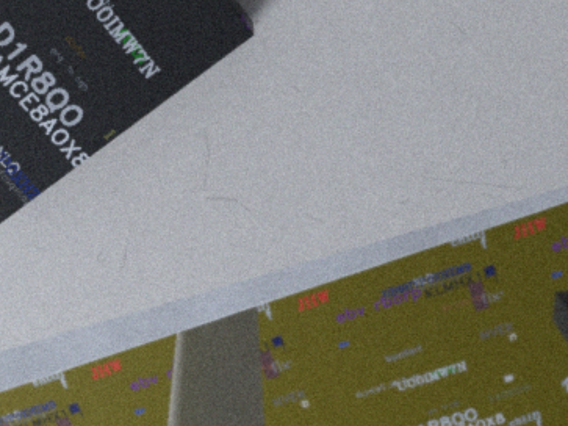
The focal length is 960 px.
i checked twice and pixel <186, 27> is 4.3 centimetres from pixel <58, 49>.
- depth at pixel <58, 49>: 31.1 centimetres.
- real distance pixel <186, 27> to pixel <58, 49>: 4.3 centimetres.
